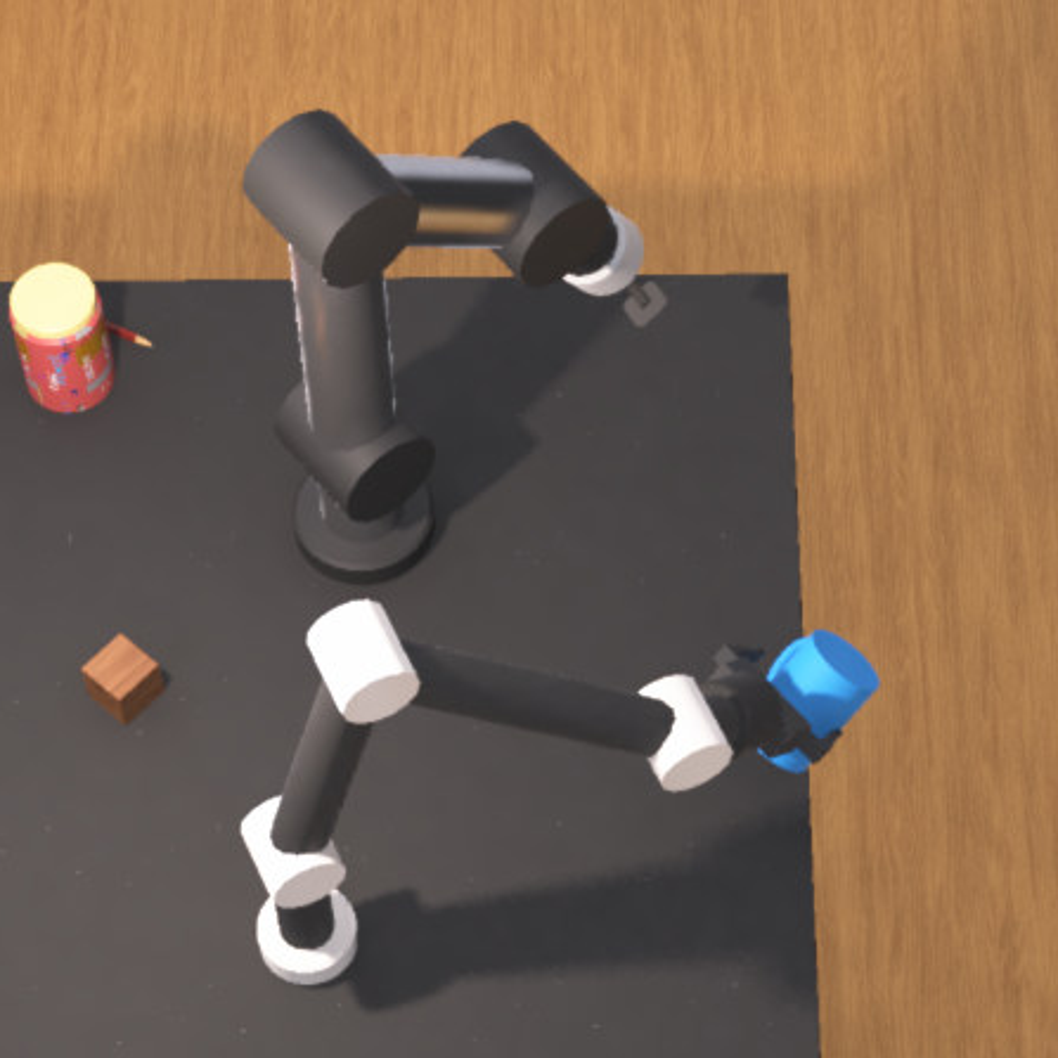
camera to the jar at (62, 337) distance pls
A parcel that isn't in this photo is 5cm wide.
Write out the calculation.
Real size ~ 8.4 cm
Endpoints: (20, 348), (105, 326)
Apparent size = sqrt((105 - 20)**2 + (348 - 326)**2) = 88 px
Focal length ~ 3670 px
Distance from the camera = focal length * real size / apparent size = 3670 * 8.4 / 88 = 350.3 cm
